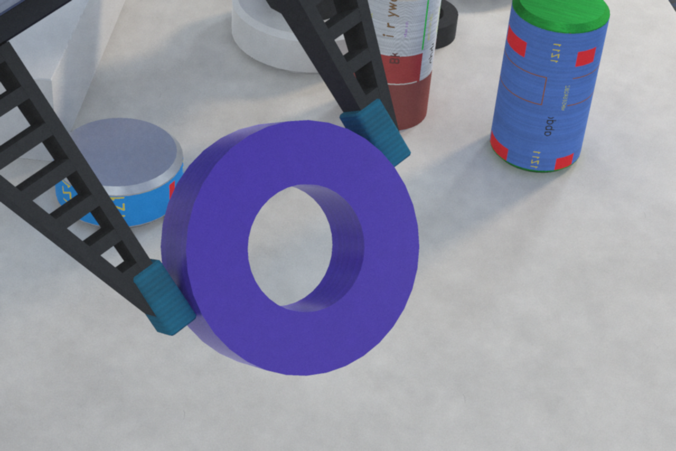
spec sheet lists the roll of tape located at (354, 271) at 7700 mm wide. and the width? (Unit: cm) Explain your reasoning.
7700 mm can't be right, so I'll go by the picture.
Depth ≈ 35.1 cm
Edges: (161, 257), (418, 240)
Apparent span = √((418 - 161)² + (257 - 240)²) = 258 px
Focal length ≈ 1380 px
True span = depth · apparent span / focal length = 35.1 · 258 / 1380 = 6.6 cm
